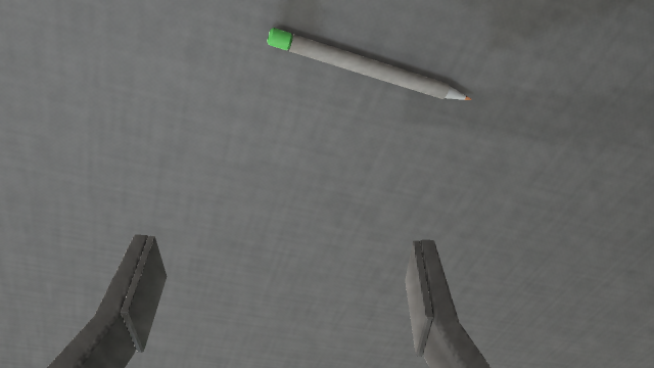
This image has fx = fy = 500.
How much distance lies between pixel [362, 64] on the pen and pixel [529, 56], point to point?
approximately 7.2 centimeters
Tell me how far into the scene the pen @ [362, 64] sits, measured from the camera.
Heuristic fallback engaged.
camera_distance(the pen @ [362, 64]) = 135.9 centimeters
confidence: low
approximately 20.5 centimeters
